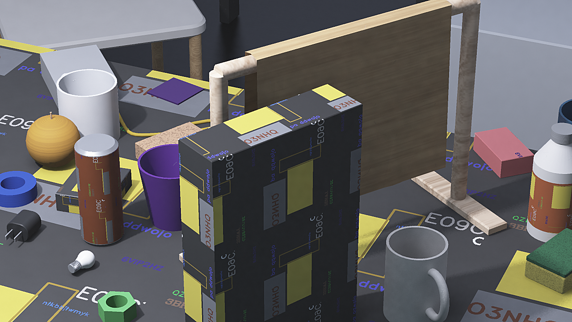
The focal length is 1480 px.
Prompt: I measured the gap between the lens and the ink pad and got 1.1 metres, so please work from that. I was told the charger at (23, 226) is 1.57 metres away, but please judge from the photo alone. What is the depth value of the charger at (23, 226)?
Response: Depth: 1.82 metres.

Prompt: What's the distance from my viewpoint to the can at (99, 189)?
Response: Somewhere near 1.78 metres.

